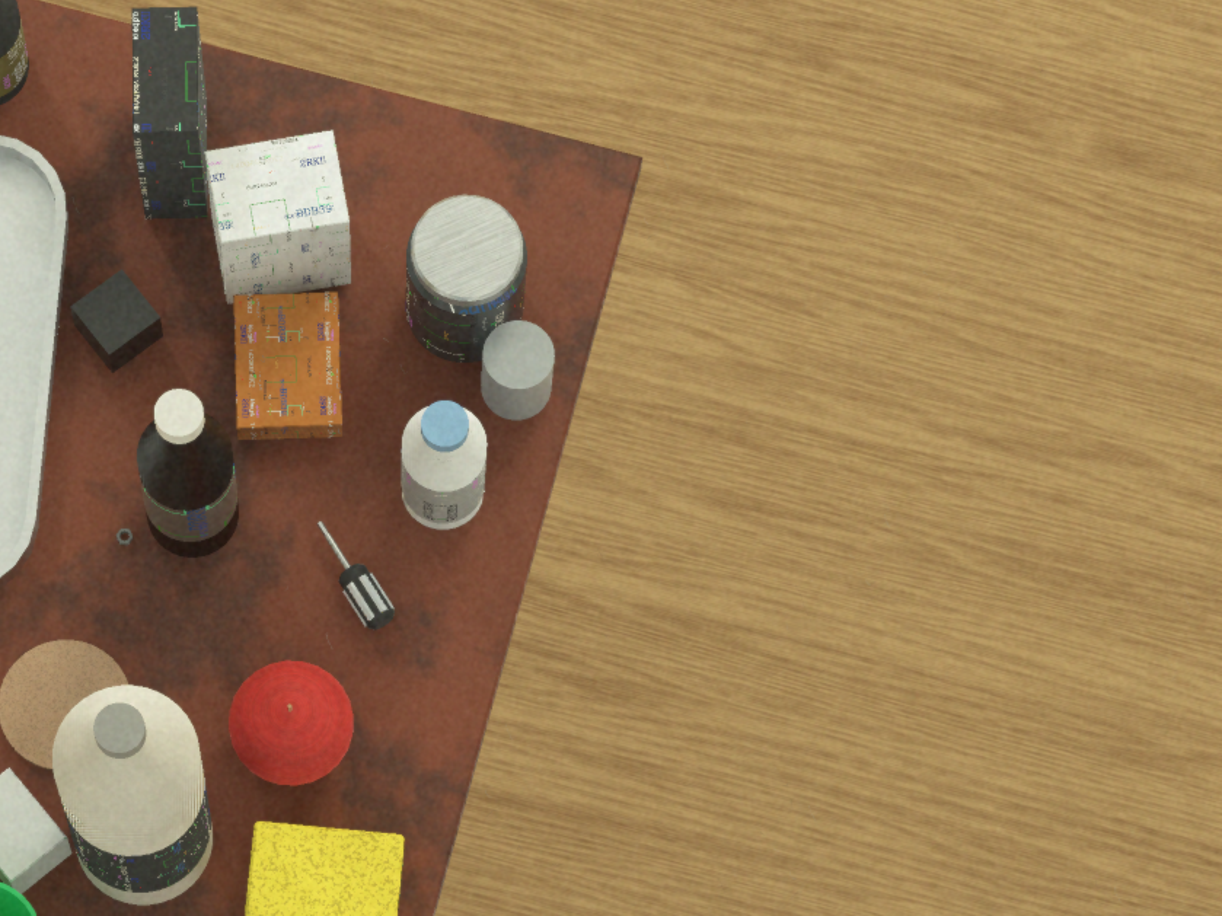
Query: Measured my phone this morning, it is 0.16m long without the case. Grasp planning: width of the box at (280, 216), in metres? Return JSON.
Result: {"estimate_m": 0.08}
